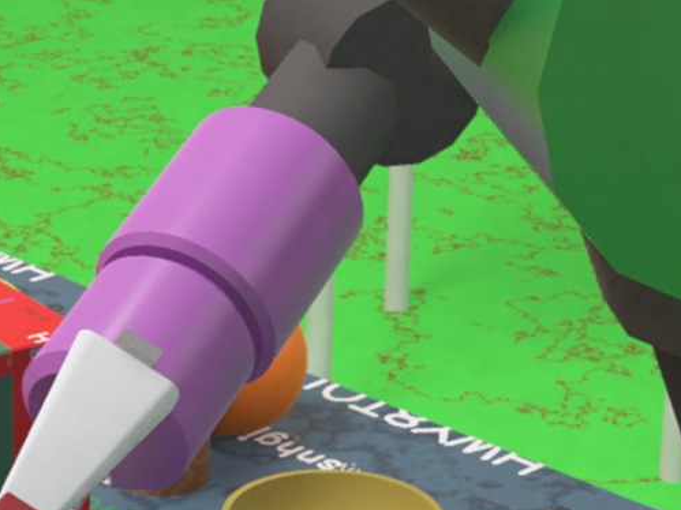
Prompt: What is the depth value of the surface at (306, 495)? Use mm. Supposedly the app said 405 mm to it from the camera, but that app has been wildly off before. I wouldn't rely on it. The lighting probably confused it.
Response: 1178

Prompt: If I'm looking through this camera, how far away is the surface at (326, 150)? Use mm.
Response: 886

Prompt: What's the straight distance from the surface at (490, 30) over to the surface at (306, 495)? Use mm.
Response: 603

